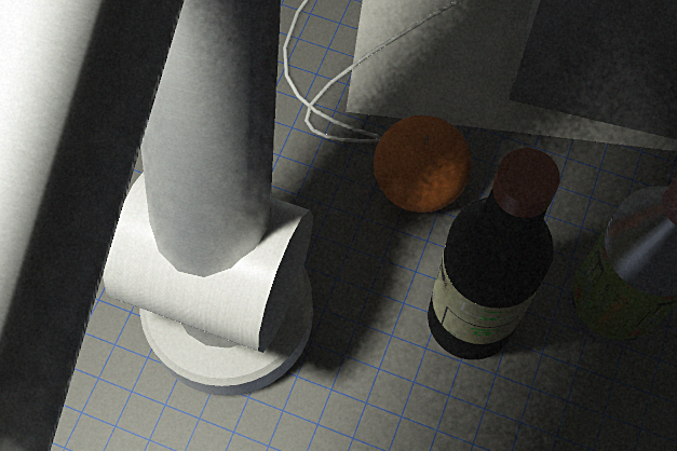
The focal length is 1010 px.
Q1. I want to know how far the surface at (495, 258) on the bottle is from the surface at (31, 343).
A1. The straight-line distance between the surface at (495, 258) on the bottle and the surface at (31, 343) is 31.9 cm.

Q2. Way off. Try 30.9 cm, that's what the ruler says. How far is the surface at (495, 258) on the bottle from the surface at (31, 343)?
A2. Between the surface at (495, 258) on the bottle and the surface at (31, 343), the distance is 30.9 cm.

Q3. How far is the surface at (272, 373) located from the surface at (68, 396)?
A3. The straight-line distance between the surface at (272, 373) and the surface at (68, 396) is 13.6 cm.

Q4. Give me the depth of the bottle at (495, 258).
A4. The depth at the bottle at (495, 258) is 52.7 cm.

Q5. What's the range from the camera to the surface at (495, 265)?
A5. The z-distance from the camera to the surface at (495, 265) is 53.1 cm.

